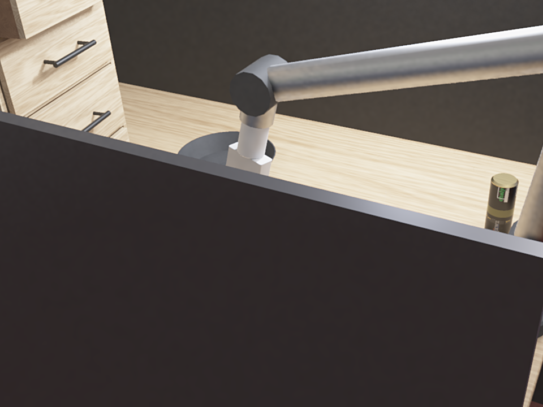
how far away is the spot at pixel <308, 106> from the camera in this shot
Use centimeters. About 183.9 cm from the camera.
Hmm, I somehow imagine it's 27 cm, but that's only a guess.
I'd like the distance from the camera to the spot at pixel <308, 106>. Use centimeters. The camera is 183.9 cm from the spot at pixel <308, 106>.
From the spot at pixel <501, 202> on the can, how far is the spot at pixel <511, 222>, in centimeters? They're about 6.2 cm apart.
